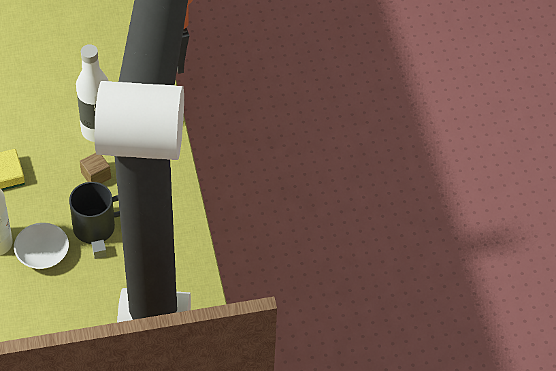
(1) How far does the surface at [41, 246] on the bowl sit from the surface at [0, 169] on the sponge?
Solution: Approx. 0.6 ft.
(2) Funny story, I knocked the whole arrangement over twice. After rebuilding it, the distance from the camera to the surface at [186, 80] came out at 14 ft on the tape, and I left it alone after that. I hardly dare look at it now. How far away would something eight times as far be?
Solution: 112 ft.
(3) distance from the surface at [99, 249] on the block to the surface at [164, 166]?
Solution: Approx. 2.3 ft.
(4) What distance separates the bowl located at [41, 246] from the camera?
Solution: Approx. 10.3 ft.
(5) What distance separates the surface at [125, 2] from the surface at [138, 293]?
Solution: Approx. 3.1 ft.
